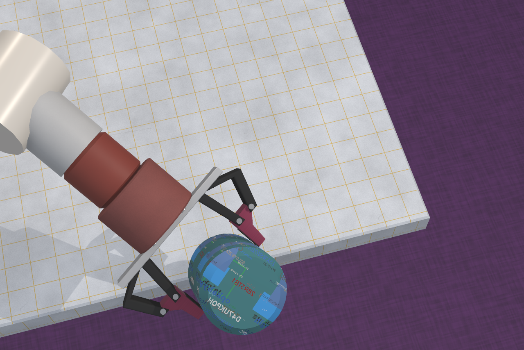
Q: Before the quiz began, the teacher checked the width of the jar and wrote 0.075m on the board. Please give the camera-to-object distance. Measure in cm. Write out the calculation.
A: Real size = 7.5 cm (given)
Opposite edges: (199, 304), (276, 261)
Size in the image = √((276 - 199)² + (304 - 261)²) = 88 px
Focal length ≈ 820 px
Depth = focal length · real size / size in the image = 820 · 7.5 / 88 = 69.9 cm
